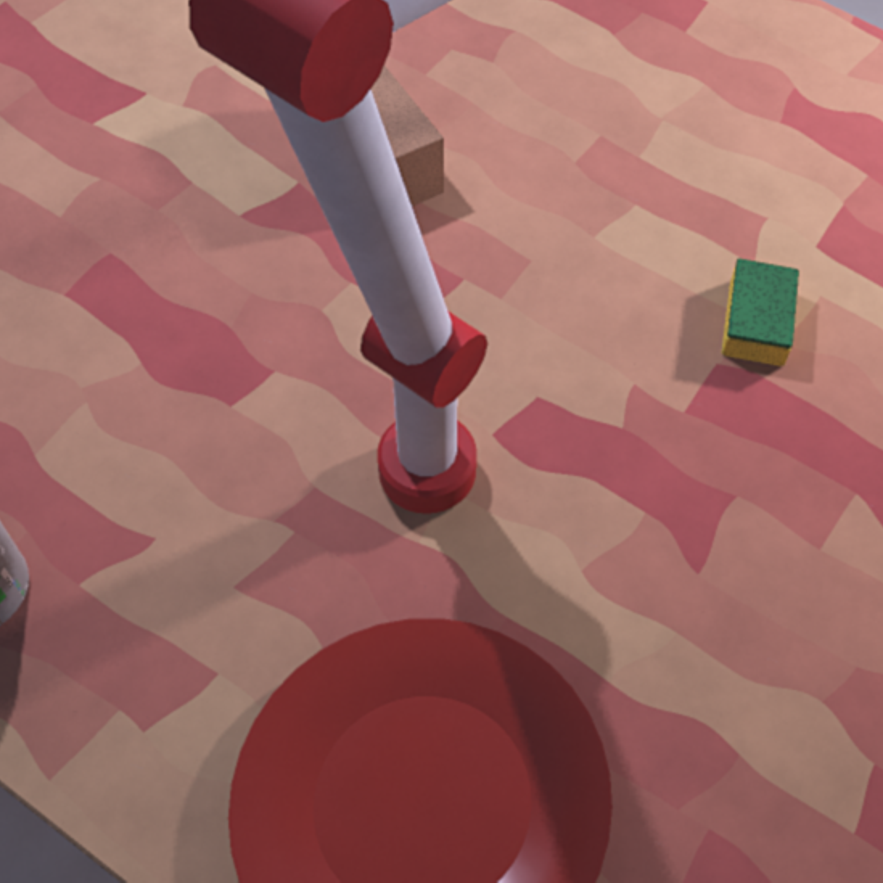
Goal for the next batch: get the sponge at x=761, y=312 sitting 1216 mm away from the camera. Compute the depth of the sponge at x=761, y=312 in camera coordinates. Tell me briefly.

The range from the camera to the sponge at x=761, y=312 is 1096 mm.

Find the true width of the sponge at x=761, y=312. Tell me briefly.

Width-wise, the sponge at x=761, y=312 comes in at 59 mm.

